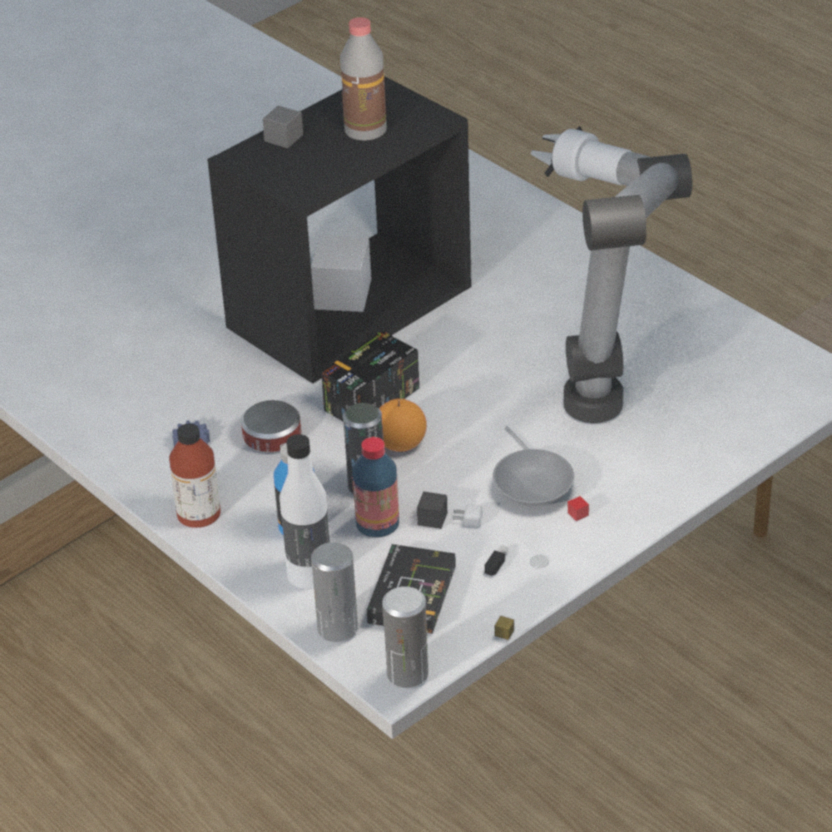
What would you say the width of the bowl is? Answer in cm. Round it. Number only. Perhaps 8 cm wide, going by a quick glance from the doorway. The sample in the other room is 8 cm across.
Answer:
11
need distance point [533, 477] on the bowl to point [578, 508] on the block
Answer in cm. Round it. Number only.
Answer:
11
